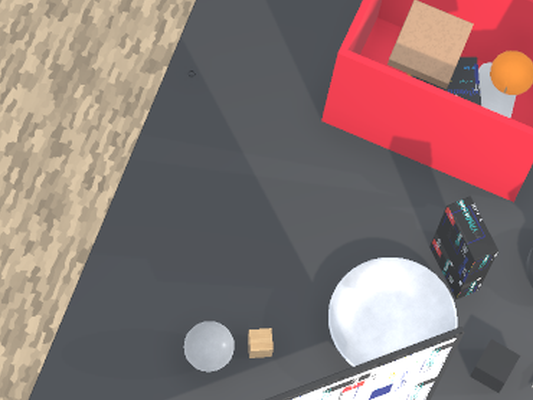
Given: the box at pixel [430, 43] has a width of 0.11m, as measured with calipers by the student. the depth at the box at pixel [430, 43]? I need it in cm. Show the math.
True size ≈ 11.0 cm (as stated)
Opposite edges: (401, 32), (458, 56)
Size in pixels = √((458 − 401)² + (56 − 32)²) = 62 px
Focal length ≈ 2000 px
Depth = focal length × true size / size in pixels = 2000 × 11.0 / 62 = 354.8 cm
